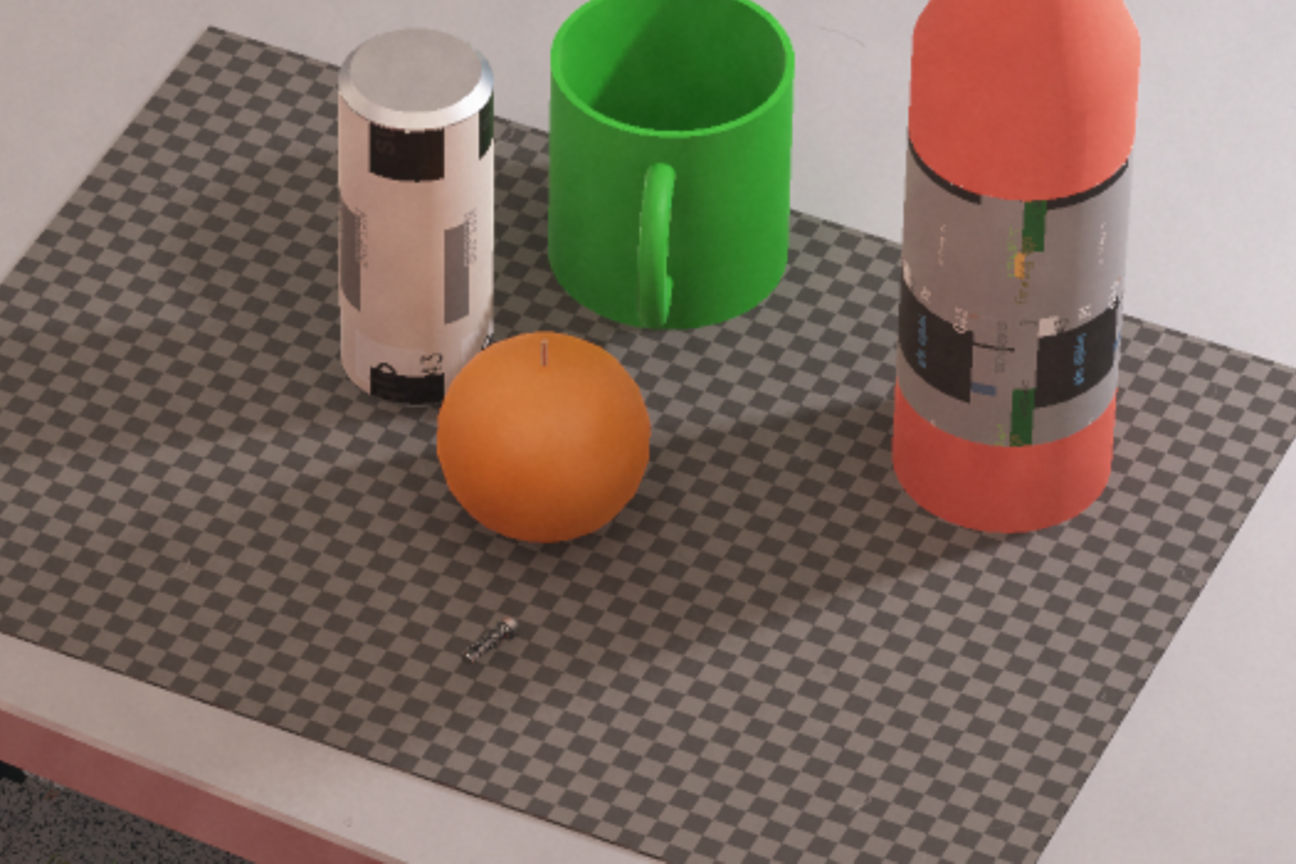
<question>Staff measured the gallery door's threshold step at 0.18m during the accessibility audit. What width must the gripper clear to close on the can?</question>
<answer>Around 0.05m across.</answer>
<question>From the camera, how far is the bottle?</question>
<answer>Its depth is about 2.69m.</answer>
